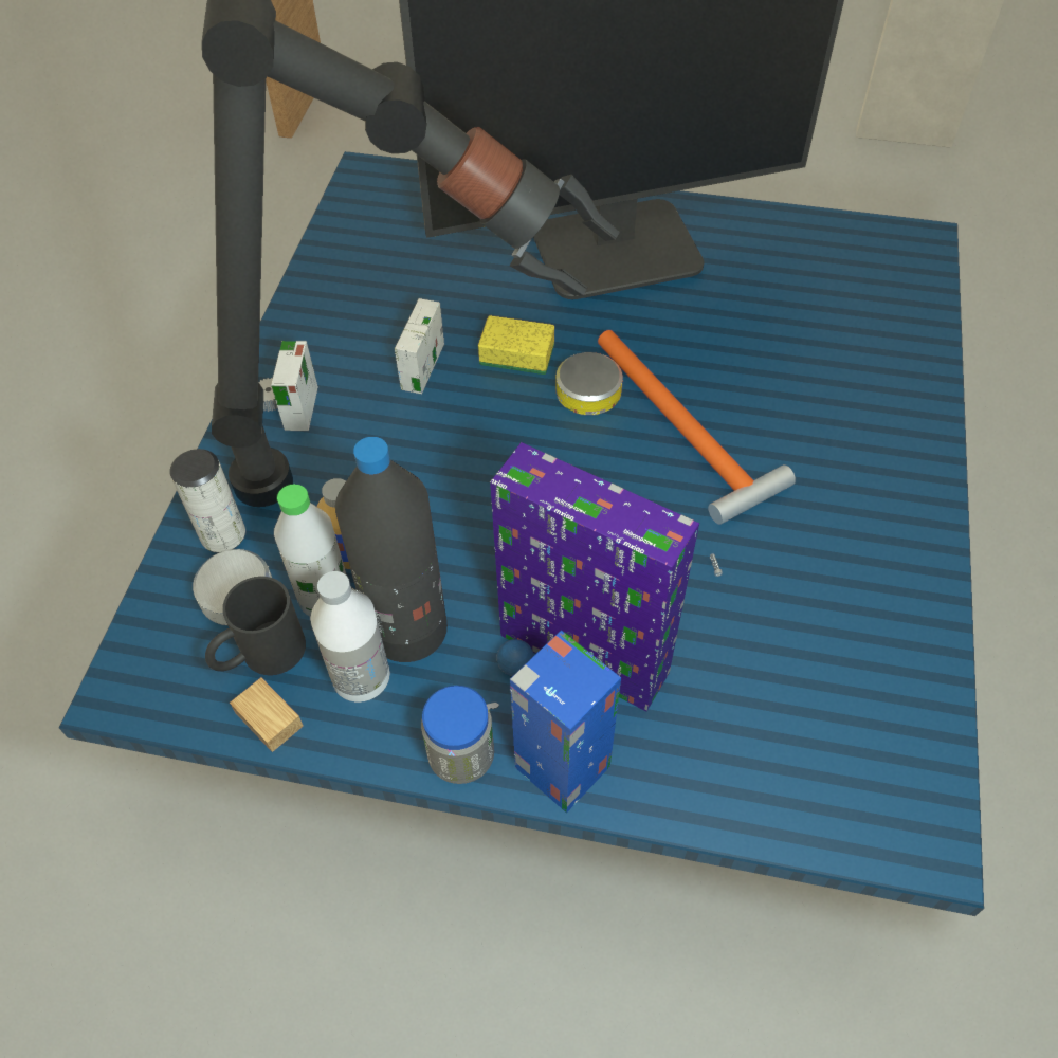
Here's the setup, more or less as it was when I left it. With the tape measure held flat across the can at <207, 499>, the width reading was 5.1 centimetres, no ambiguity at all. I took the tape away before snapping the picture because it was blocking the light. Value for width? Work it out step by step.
Real span: about 5.1 cm (given)
There's nothing to calculate: the width is 5.1 cm.
